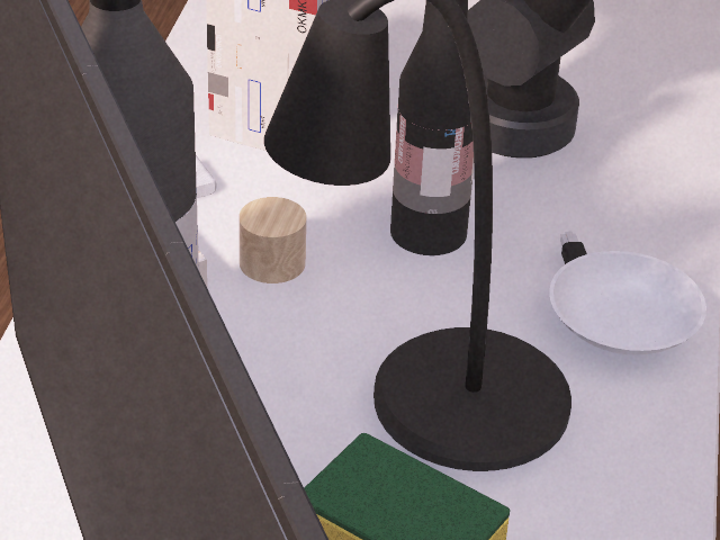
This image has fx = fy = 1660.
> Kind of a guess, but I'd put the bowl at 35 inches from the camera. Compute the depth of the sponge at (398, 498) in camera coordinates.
It's roughly 41 inches from the lens.
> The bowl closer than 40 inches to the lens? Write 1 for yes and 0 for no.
0
